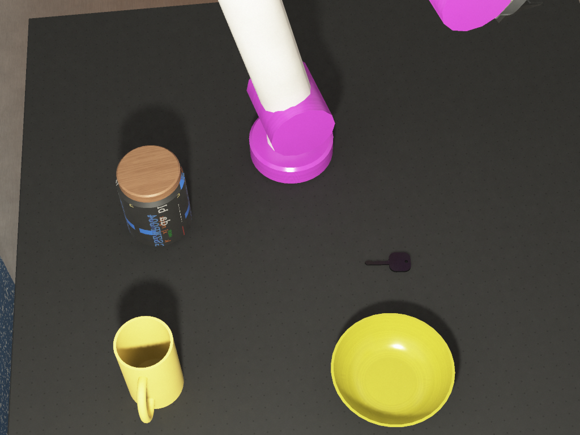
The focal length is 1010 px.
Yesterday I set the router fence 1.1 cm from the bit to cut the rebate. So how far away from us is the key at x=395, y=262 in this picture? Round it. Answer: around 130 cm
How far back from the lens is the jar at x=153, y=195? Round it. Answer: around 122 cm
